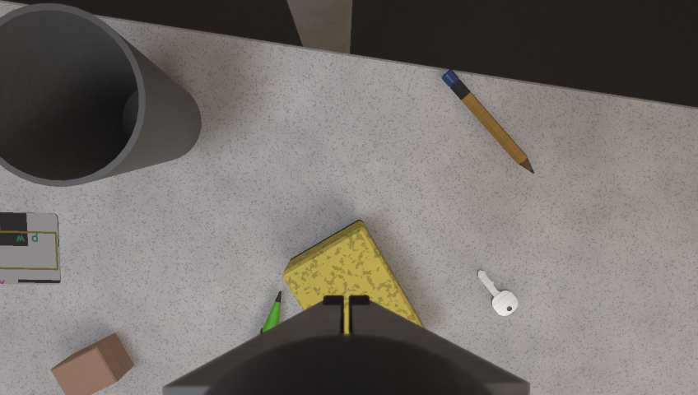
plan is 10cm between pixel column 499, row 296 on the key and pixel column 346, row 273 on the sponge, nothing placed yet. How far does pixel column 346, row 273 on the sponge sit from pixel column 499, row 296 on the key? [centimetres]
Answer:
12.4cm.
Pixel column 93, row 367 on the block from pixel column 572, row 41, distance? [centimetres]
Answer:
136.9cm.
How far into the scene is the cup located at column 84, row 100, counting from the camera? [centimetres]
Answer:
24cm.
